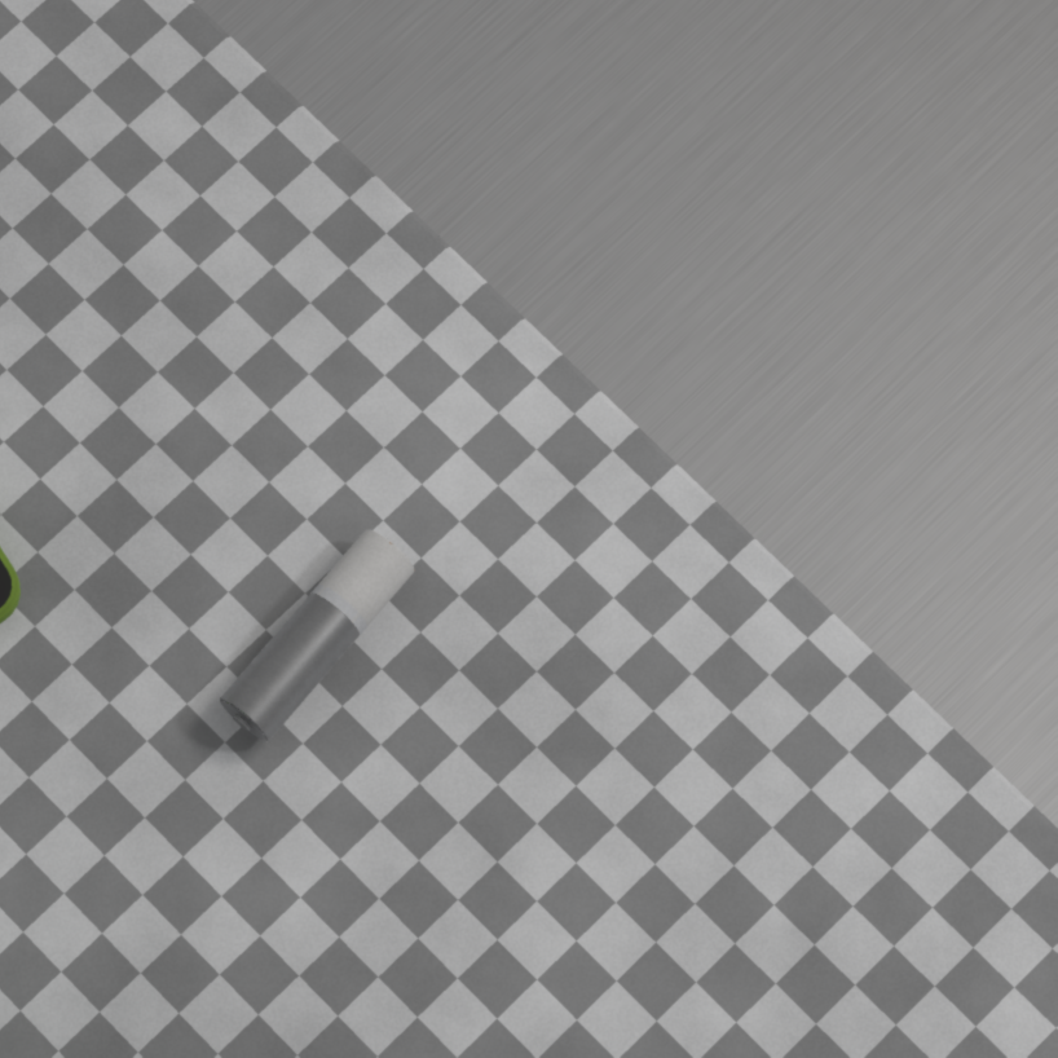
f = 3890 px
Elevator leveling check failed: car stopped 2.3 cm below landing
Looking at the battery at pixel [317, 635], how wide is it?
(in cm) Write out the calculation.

Depth ≈ 109.5 cm
Endpoints: (293, 614), (340, 655)
Span in pixels = sqrt((340 - 293)^2 + (655 - 614)^2) = 62 px
Physical span = depth * span in pixels / focal length = 109.5 * 62 / 3890 = 1.7 cm
